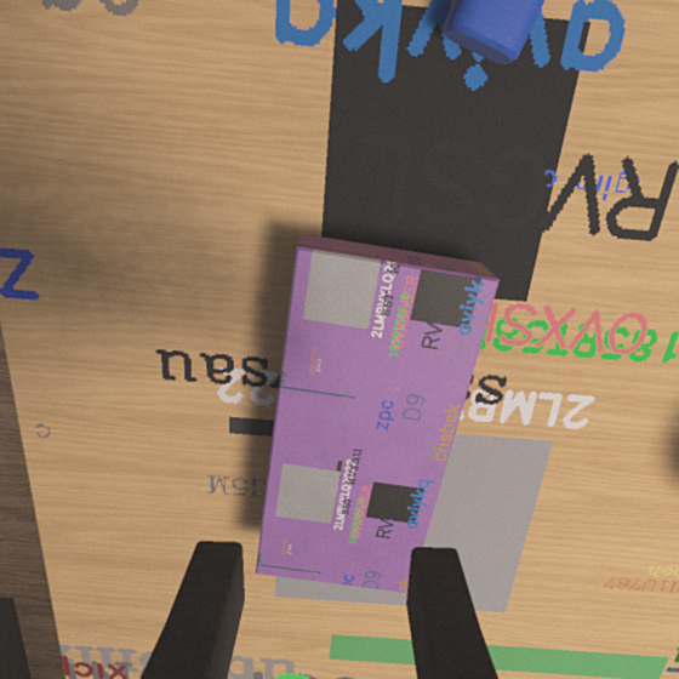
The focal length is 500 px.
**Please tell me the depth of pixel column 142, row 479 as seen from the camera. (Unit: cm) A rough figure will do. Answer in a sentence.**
I'd estimate 22 centimeters.

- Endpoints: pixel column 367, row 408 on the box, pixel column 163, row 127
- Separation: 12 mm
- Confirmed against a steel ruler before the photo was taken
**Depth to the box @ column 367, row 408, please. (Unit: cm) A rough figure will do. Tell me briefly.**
18 centimeters, roughly.

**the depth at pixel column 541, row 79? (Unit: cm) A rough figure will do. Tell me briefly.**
About 16 centimeters.

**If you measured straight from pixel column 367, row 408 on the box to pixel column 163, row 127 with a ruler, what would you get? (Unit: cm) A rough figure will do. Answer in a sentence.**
It looks closer to 12 centimeters, so I'd double-check that 12 mm.

